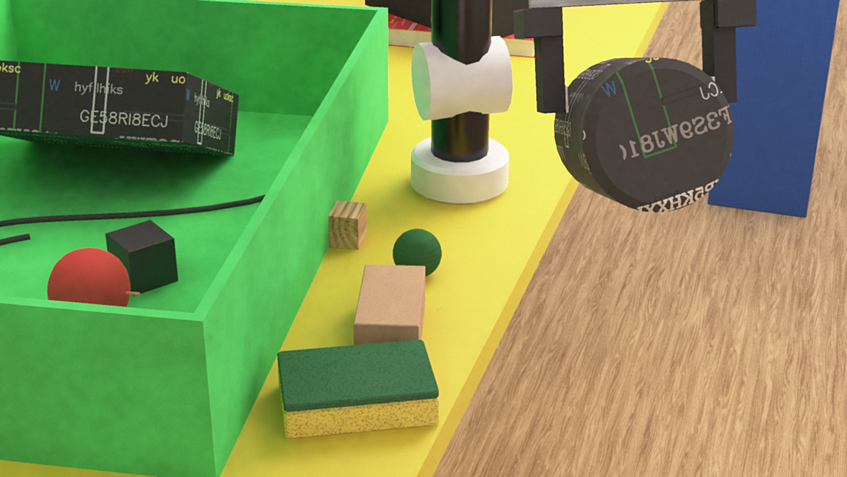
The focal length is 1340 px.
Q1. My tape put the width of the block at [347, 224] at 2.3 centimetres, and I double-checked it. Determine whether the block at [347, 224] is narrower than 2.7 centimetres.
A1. yes

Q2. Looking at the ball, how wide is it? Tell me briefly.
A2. 2.8 centimetres wide.

